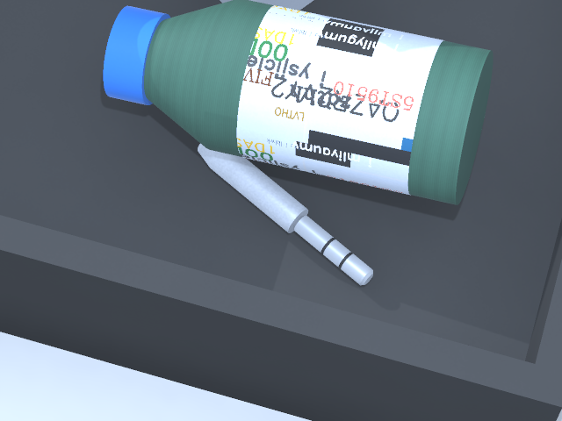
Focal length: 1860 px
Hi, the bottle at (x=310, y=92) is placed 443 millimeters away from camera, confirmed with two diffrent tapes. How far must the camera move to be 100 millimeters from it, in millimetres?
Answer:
343
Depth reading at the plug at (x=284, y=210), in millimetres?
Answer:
468
